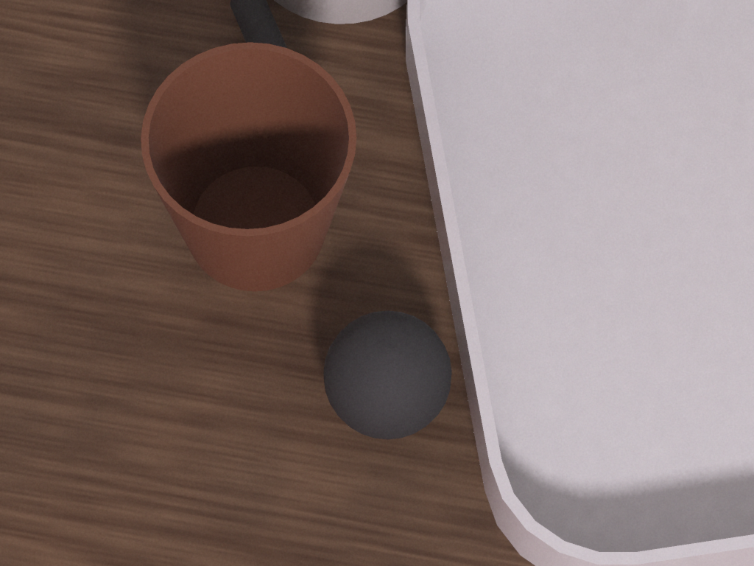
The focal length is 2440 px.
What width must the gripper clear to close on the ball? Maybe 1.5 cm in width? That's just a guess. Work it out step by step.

Distance from the camera ≈ 98.0 cm
Edges: (342, 329), (432, 419)
Size in pixels = √((432 − 342)² + (419 − 329)²) = 127 px
Physical size = distance from the camera × size in pixels / focal length = 98.0 × 127 / 2440 = 5.1 cm
